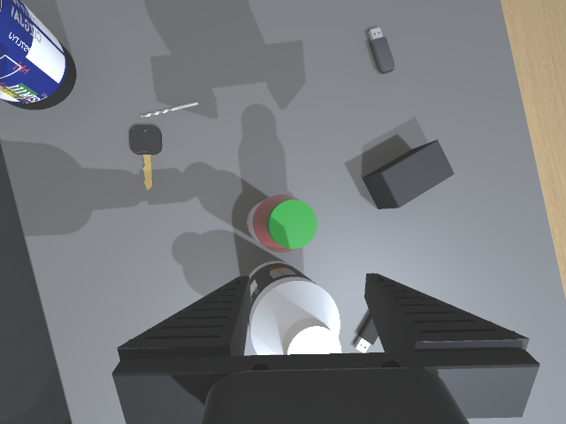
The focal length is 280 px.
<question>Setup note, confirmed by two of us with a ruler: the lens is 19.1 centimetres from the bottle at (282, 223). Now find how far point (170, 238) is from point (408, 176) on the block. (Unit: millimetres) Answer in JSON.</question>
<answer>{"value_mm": 256}</answer>
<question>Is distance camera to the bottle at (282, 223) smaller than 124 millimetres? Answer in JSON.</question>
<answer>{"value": false}</answer>
